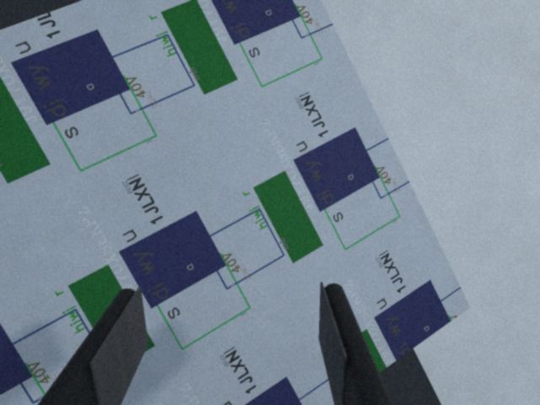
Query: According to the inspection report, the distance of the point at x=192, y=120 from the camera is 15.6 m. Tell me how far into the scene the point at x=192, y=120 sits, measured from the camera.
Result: It looks closer to 15.6 centimetres, so I'd double-check that 15.6 m.
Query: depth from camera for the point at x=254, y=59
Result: Approximately 16.3 centimetres
